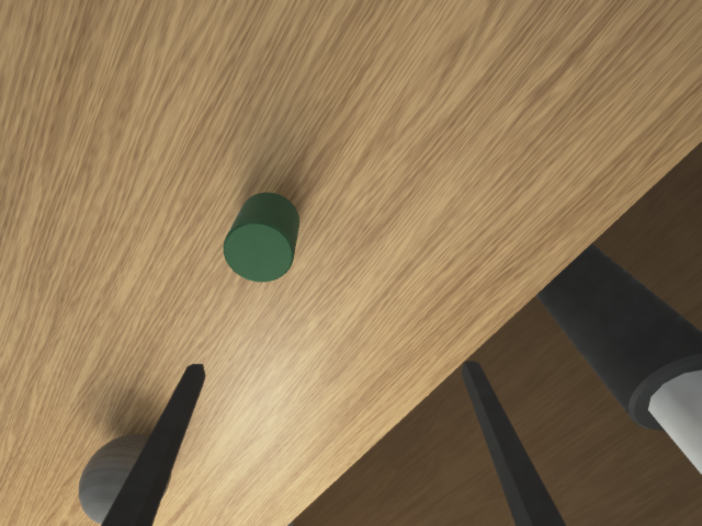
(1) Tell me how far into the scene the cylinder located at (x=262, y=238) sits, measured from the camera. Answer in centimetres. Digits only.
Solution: 21
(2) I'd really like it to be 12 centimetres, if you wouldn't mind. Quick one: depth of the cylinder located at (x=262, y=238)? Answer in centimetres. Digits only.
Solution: 21
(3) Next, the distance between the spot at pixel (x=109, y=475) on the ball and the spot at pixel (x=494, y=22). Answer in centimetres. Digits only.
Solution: 39
